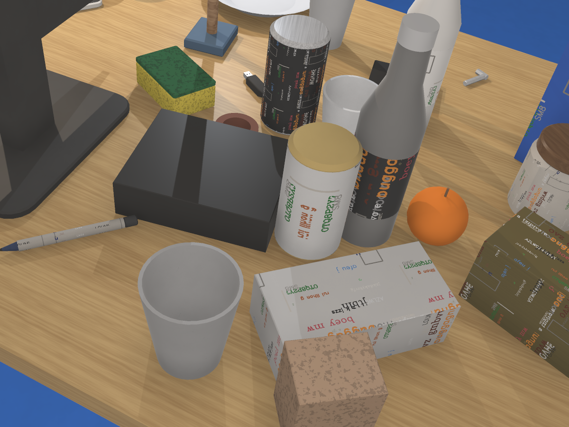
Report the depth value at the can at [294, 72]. 710 mm
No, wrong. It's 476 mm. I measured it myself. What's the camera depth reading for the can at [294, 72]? 476 mm
